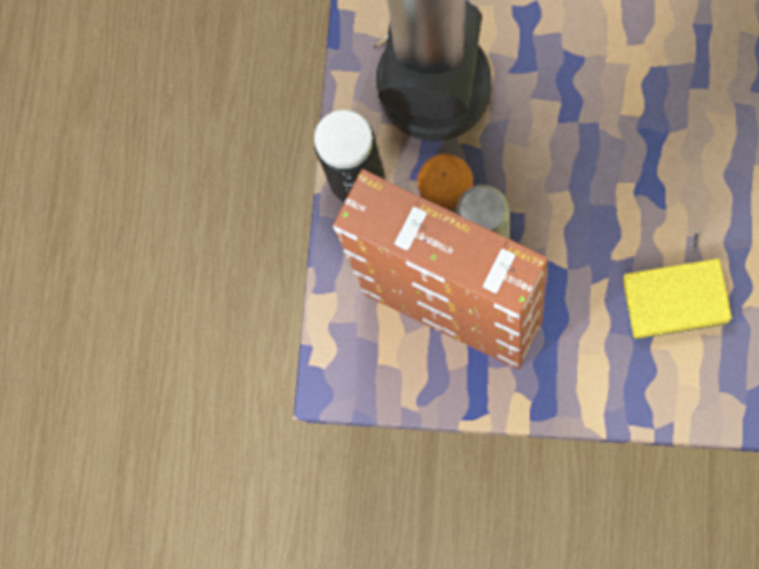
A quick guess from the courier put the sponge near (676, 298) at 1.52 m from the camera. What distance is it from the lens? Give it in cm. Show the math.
Actual span ≈ 10.3 cm
Endpoints: (628, 307), (724, 291)
Apparent span = √((724 − 628)² + (307 − 291)²) = 97 px
Focal length ≈ 1620 px
Distance = focal length × actual span ÷ apparent span = 1620 × 10.3 ÷ 97 = 172.0 cm
